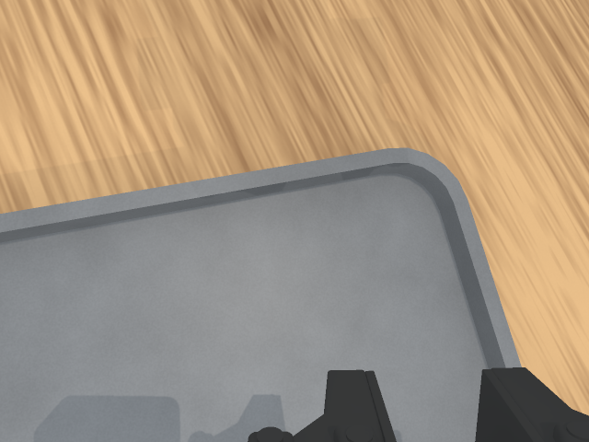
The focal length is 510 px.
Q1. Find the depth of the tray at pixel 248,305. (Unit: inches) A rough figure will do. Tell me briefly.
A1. 8 in.

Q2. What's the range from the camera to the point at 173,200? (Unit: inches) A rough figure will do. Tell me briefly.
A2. Roughly 7 in.

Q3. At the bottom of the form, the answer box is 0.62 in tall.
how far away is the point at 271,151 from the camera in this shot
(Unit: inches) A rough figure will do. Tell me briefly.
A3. About 8 in from the camera.

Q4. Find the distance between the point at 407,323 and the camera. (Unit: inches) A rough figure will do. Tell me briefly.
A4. 8 in or so.

